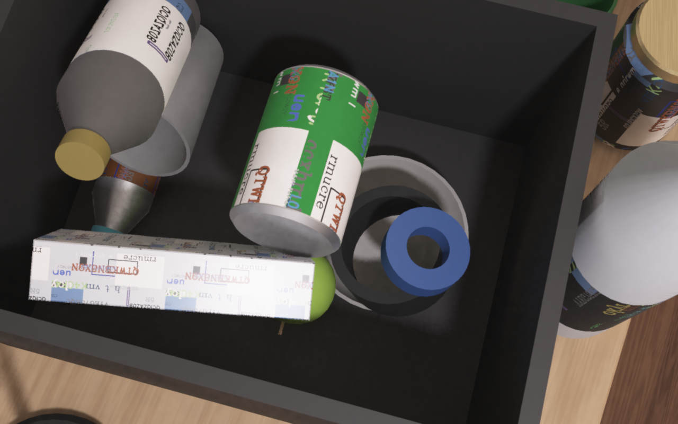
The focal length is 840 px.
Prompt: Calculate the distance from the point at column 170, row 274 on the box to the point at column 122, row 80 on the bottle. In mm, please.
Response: They're about 125 millimeters apart.

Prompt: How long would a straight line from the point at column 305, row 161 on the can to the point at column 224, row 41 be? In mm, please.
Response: The distance is about 242 millimeters.

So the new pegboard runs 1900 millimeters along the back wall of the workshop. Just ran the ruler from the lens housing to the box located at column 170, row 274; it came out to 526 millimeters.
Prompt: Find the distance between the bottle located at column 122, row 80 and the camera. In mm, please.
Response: The depth is 525 millimeters.

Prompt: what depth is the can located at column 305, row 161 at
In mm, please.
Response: Depth: 520 millimeters.

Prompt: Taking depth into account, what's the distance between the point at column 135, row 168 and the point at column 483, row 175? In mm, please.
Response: I get 303 millimeters.

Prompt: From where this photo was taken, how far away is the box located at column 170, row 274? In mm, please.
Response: The depth is 526 millimeters.

